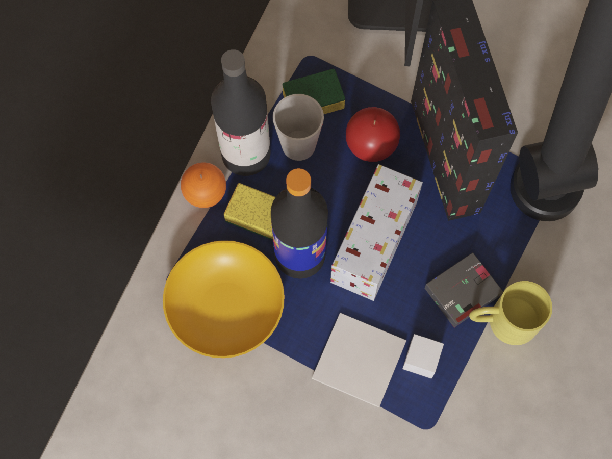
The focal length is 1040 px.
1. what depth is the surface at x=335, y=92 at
Looks like 1.6m.
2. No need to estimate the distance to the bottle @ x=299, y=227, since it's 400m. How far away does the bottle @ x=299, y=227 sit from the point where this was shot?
It looks closer to 1.35m, so I'd double-check that 400m.
